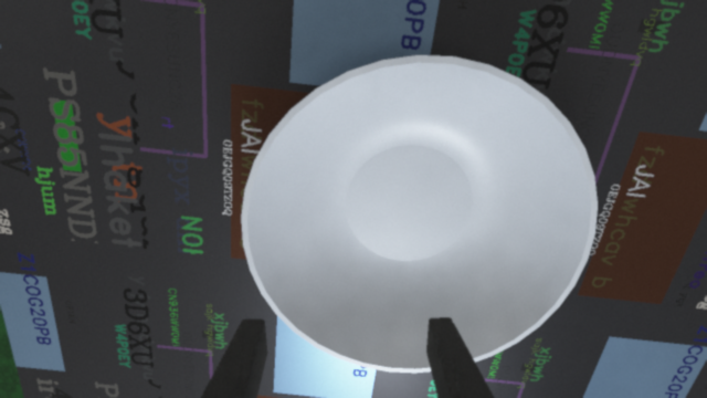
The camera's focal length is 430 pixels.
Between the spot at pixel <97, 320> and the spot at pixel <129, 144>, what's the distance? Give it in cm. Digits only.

13.3

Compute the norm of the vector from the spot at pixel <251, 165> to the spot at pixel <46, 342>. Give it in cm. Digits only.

20.4

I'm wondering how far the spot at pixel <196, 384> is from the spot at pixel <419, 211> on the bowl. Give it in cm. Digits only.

20.9

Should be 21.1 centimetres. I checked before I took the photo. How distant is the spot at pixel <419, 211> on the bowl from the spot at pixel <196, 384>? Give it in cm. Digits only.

21.1

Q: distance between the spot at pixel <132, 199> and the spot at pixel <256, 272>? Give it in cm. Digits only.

9.8

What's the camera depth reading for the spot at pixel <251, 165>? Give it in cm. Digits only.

25.1

